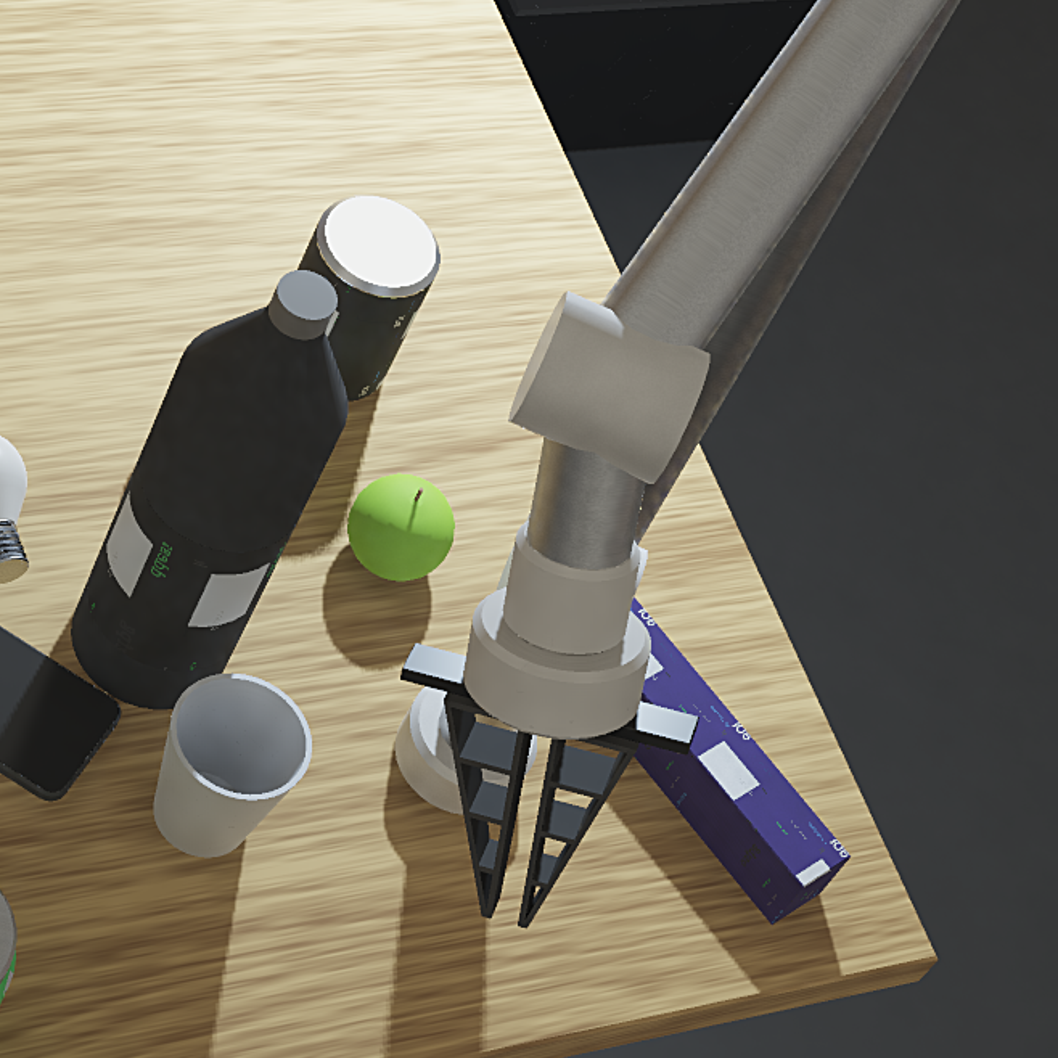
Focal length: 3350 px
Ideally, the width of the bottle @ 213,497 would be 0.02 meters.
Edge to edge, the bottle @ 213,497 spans 0.09 meters.
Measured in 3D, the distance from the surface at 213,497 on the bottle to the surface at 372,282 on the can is 0.27 meters.
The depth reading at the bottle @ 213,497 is 1.66 meters.
